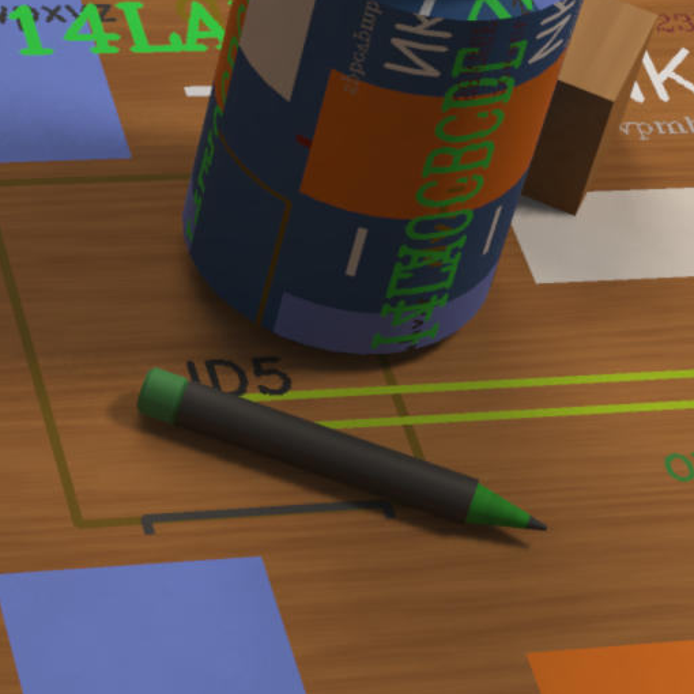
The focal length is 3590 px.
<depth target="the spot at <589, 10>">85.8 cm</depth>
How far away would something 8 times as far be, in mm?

6864 mm

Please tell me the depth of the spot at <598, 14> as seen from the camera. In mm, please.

858 mm

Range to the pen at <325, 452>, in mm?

776 mm

